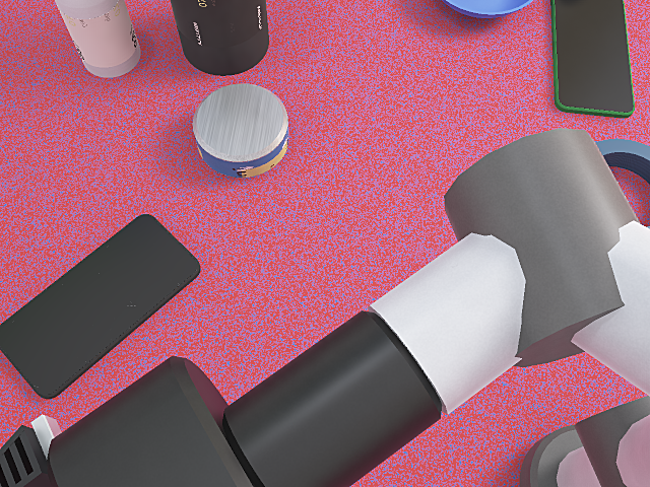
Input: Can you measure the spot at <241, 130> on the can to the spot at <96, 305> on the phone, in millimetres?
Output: 193
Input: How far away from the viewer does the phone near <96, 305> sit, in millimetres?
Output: 548
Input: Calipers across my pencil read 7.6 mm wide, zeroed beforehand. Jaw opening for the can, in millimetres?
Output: 83
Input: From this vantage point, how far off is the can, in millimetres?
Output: 592
